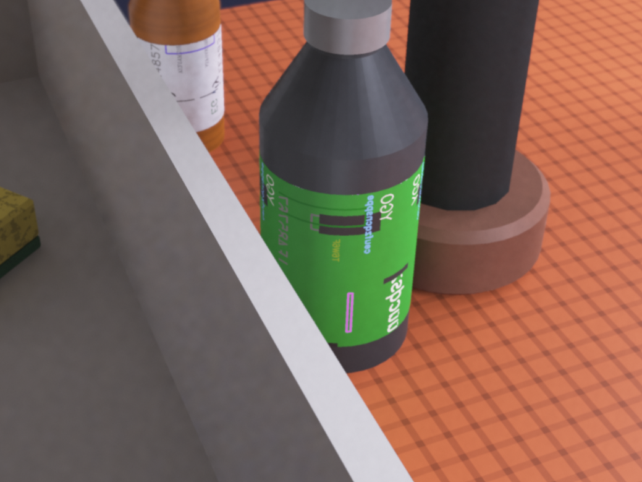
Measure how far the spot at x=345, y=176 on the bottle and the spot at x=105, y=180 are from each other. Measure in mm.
140 millimetres
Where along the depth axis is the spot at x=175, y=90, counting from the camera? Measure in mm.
525 millimetres
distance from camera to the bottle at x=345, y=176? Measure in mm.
371 millimetres
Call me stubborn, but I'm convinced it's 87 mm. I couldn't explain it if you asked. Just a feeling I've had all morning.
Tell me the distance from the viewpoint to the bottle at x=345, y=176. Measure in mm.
371 millimetres
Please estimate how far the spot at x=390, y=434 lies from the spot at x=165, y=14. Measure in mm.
227 millimetres
